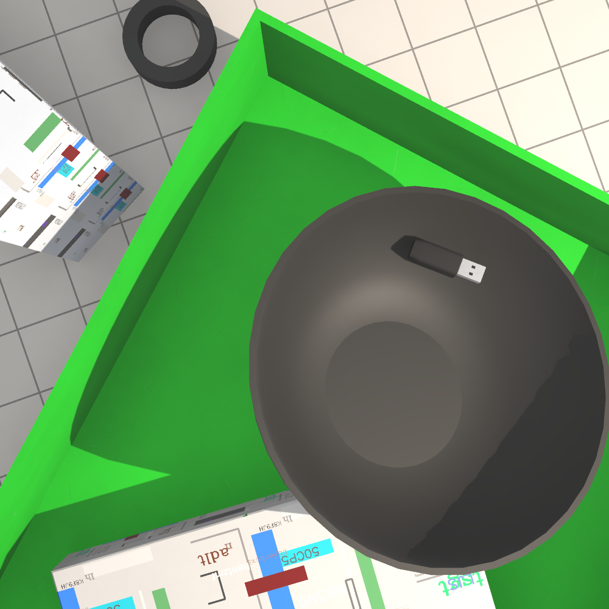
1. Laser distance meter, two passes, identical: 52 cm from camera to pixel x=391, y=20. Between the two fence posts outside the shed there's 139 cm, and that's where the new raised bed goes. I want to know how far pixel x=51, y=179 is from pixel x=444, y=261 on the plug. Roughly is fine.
Around 16 cm.
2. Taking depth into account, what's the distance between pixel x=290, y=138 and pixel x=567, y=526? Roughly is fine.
Around 20 cm.
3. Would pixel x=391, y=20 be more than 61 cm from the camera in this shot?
Nope.
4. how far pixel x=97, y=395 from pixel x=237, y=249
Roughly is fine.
Around 8 cm.
